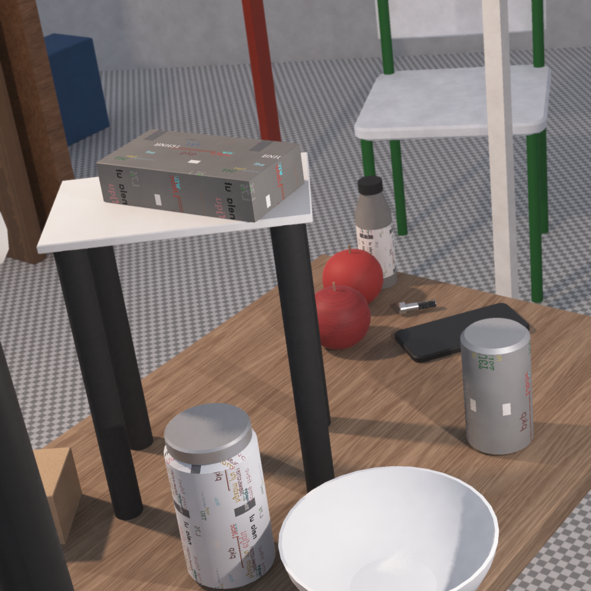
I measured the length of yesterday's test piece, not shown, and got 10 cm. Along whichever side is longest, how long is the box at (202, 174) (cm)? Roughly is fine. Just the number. 18
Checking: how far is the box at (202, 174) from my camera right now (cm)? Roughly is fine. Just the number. 103
